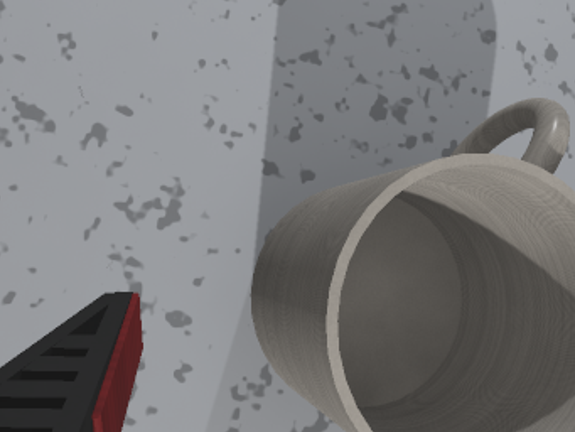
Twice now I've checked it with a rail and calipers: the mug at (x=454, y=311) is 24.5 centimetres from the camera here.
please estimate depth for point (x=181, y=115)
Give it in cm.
22.1
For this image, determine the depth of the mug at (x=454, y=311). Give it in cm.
24.5
